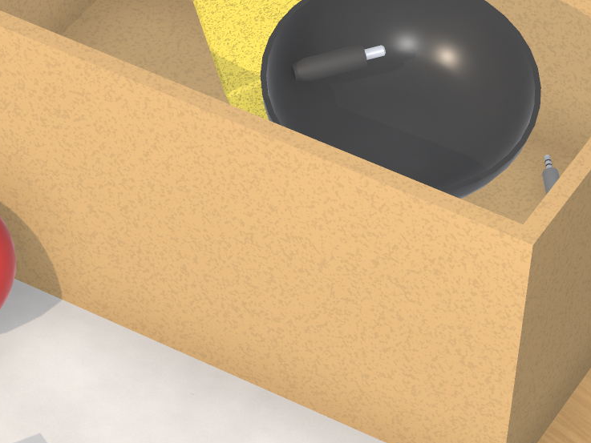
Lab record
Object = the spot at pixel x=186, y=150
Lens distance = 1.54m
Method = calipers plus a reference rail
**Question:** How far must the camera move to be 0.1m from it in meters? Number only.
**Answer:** 1.44

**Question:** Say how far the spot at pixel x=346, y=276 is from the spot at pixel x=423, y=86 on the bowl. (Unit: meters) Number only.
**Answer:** 0.15

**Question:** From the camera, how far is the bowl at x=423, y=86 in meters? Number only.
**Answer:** 1.64

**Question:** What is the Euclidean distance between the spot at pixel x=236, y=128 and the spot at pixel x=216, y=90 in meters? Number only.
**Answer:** 0.27

